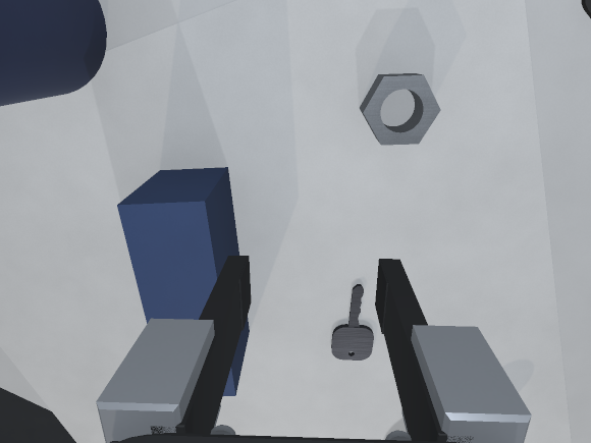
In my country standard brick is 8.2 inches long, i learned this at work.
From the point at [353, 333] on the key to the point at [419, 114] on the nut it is 5.6 inches.
